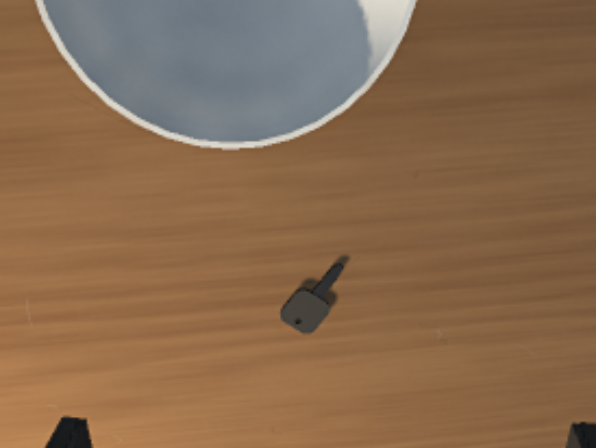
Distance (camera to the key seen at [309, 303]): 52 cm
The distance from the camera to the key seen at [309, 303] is 52 cm.
